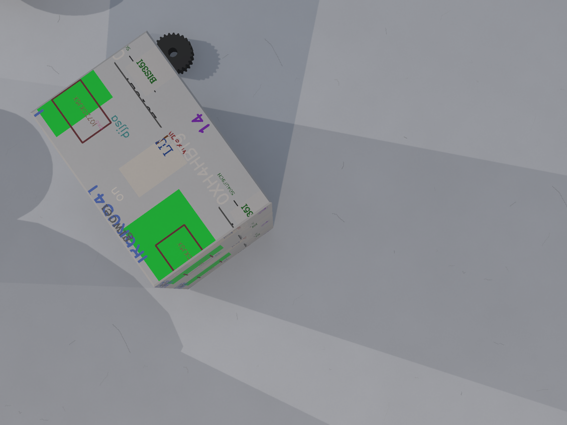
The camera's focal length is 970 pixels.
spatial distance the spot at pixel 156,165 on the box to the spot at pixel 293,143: 174 mm
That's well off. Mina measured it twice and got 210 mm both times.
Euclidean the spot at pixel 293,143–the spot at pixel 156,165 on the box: 210 mm
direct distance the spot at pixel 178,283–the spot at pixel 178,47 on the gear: 191 mm
